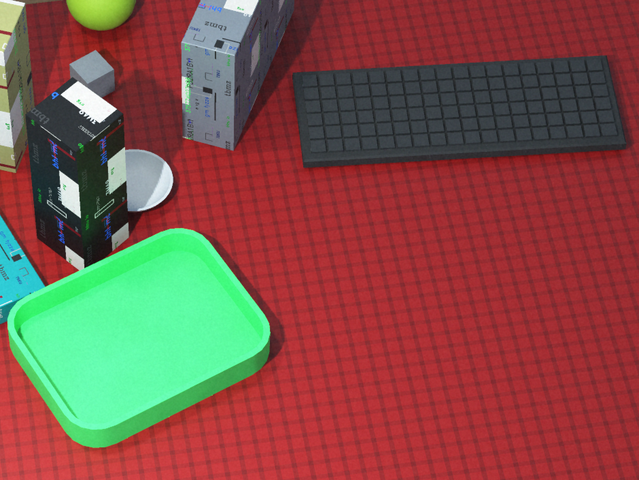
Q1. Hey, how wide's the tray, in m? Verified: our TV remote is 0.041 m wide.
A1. 0.24 m.

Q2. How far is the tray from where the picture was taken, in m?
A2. 2.52 m.

